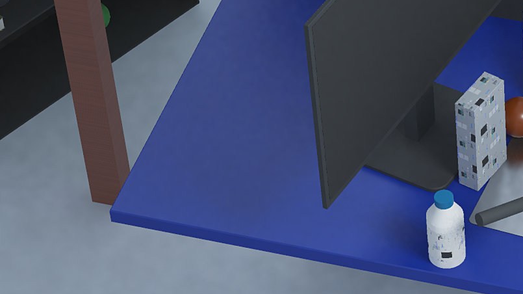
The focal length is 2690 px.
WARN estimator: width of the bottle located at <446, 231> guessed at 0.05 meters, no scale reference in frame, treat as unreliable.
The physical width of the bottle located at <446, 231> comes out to 0.06 meters.
